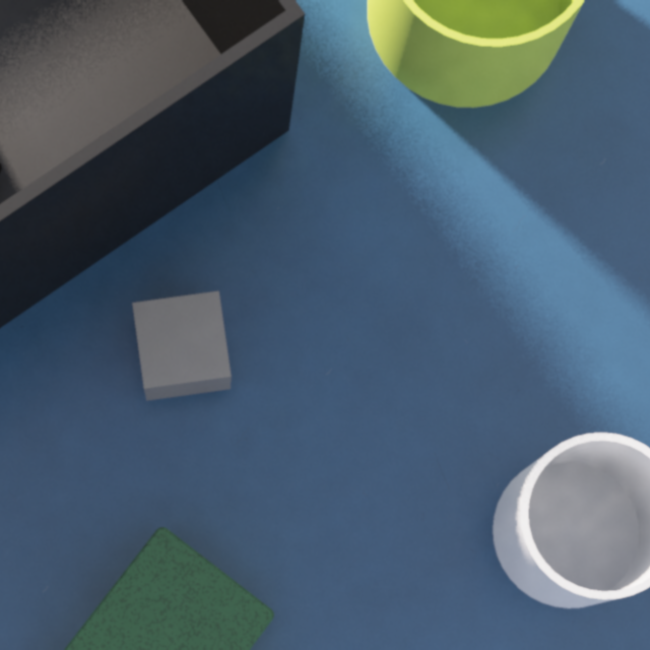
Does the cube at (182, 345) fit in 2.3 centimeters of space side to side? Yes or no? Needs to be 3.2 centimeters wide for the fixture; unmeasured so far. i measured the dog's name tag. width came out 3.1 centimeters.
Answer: no
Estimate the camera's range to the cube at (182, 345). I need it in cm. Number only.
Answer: 92.8
